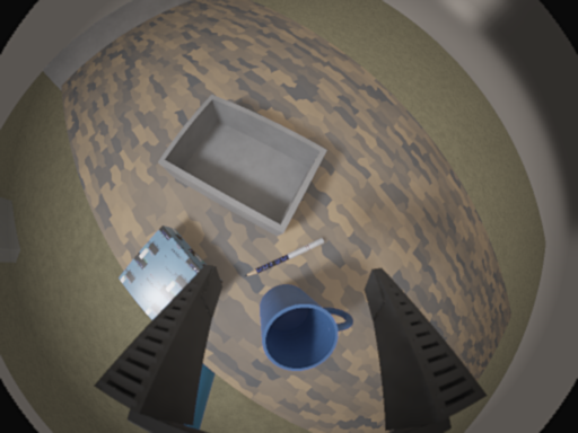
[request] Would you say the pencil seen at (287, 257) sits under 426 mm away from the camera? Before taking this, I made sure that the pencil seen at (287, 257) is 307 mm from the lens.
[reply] yes
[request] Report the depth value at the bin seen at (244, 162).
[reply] 324 mm
